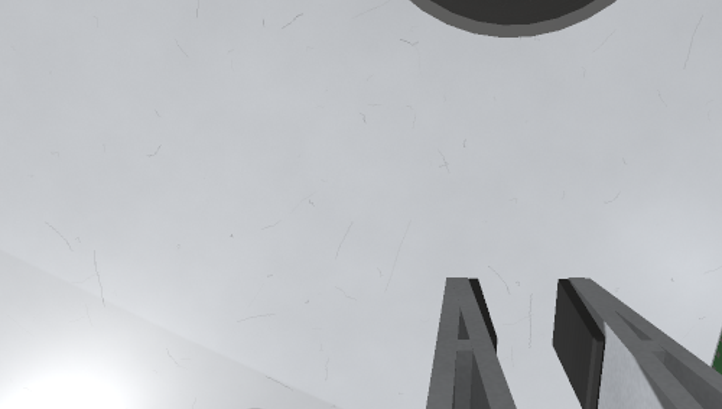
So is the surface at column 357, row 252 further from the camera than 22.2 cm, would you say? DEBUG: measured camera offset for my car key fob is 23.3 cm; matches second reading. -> yep
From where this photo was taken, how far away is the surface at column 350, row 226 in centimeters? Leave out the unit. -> 30
